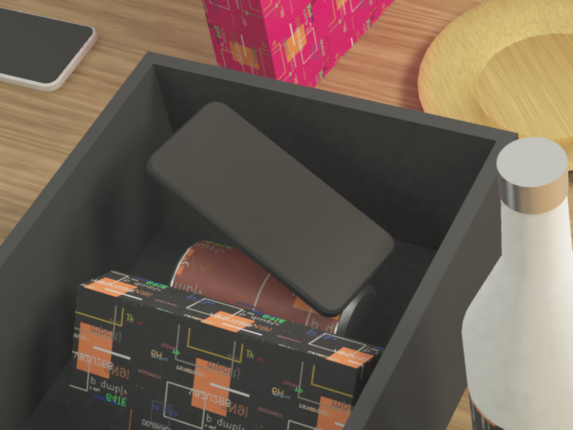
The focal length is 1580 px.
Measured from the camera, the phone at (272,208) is 95.2 cm away.
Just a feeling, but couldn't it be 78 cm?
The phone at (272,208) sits 95.2 cm from the camera.
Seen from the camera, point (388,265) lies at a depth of 104.3 cm.
